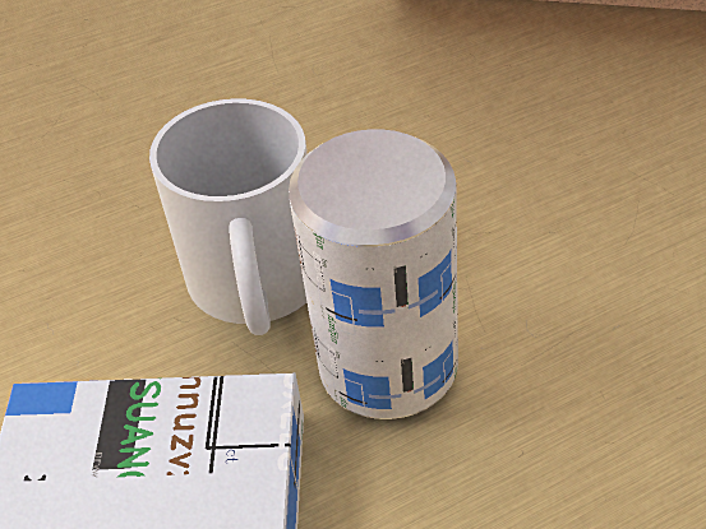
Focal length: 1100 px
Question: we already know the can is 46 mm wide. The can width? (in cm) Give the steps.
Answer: Real size ≈ 4.6 cm (from the question)
There's nothing to calculate: the width is 4.6 cm.
